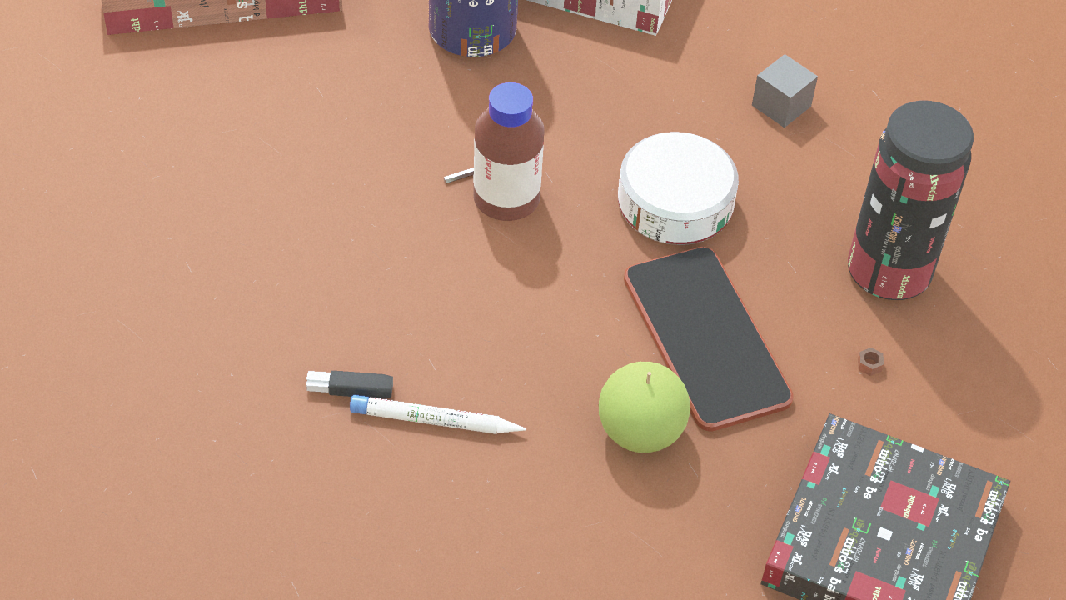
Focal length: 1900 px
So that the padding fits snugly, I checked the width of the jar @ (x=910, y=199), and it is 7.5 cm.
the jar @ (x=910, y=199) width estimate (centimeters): 7.5
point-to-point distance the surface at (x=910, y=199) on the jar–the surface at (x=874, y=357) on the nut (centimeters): 14.9
